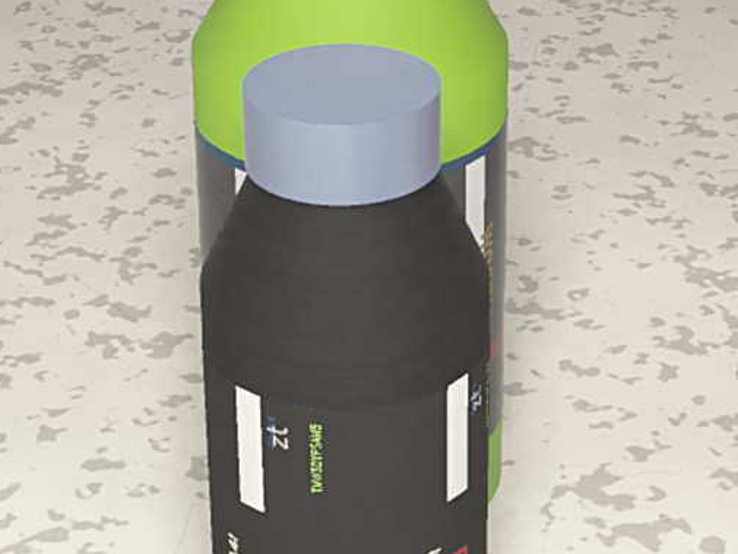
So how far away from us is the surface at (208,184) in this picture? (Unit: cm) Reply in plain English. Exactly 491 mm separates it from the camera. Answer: Relative to the camera, the surface at (208,184) sits at a depth of 49.1 cm.
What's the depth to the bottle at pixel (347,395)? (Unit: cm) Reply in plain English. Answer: Relative to the camera, the bottle at pixel (347,395) sits at a depth of 42.1 cm.
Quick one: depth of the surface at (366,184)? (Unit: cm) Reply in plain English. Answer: The distance from the camera to the surface at (366,184) is 41.2 cm.
